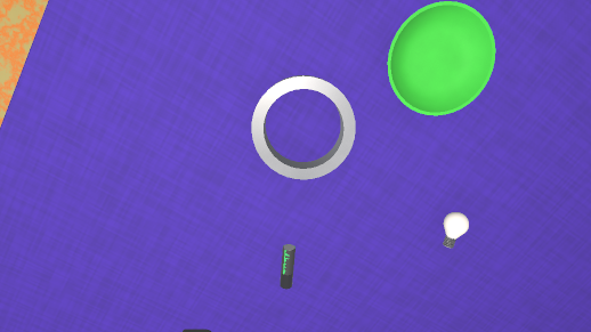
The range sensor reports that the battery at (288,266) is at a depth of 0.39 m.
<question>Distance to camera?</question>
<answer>0.39 m</answer>
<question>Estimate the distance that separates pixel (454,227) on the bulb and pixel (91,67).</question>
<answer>about 0.393 m</answer>
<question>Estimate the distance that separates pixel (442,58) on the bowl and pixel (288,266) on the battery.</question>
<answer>about 0.265 m</answer>
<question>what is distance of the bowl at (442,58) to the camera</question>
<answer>about 0.338 m</answer>
